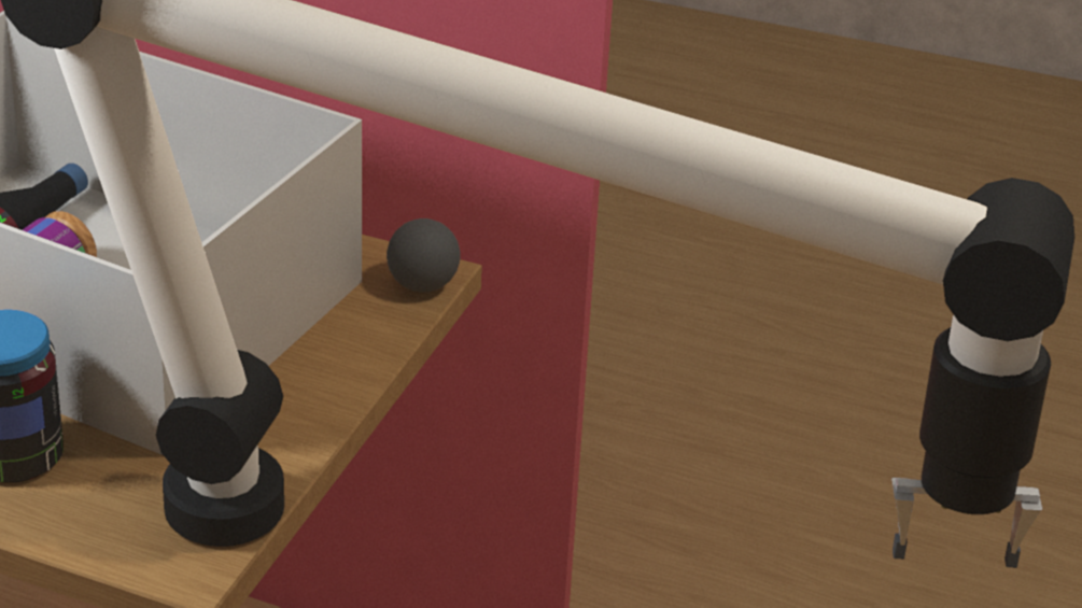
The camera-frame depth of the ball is 6.2 feet.
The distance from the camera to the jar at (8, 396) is 5.4 feet.
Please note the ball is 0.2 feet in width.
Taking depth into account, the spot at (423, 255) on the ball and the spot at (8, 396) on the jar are 1.3 feet apart.
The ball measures 0.2 feet across.
